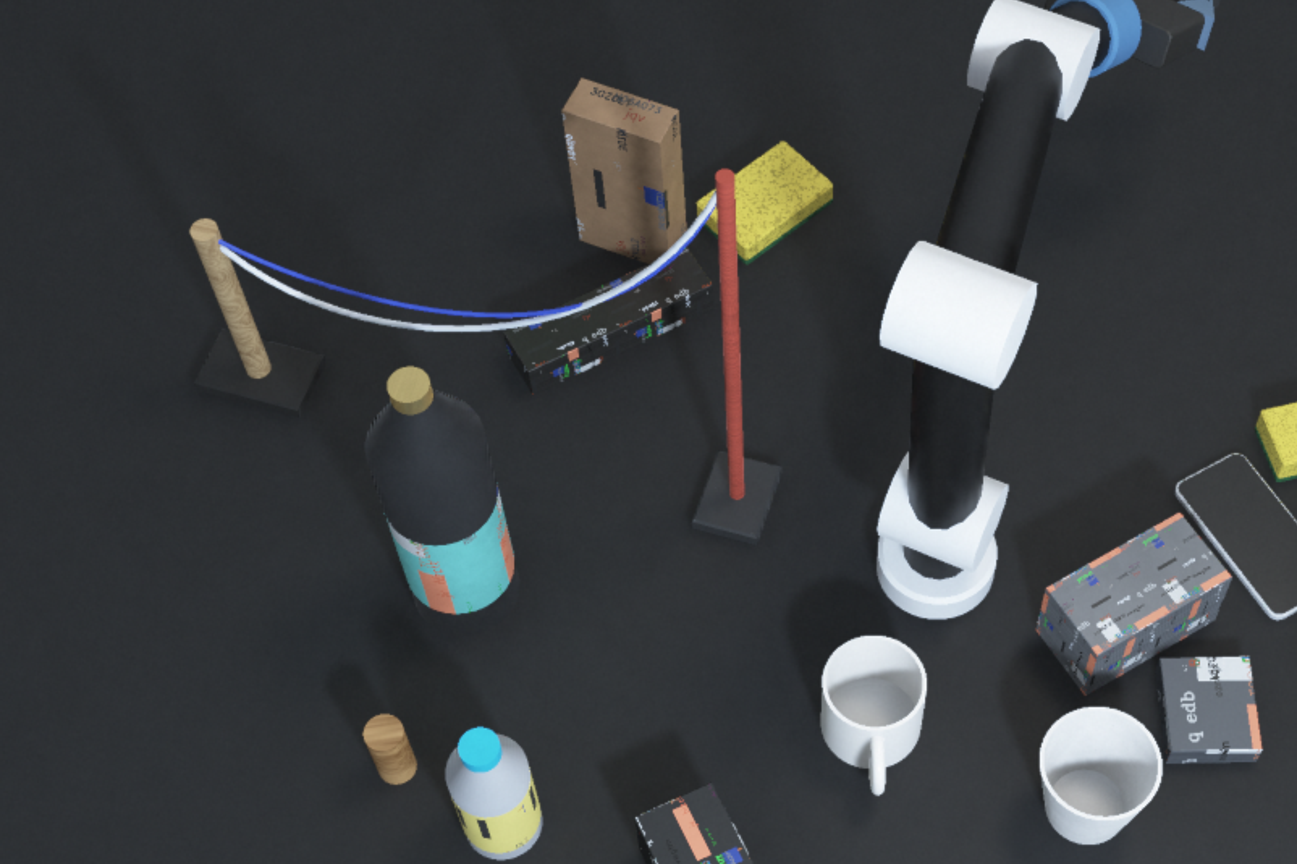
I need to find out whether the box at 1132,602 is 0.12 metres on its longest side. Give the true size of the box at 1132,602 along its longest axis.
Roughly 0.15 metres at its longest.
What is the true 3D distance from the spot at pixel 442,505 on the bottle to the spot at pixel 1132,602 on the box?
0.54 metres or so.
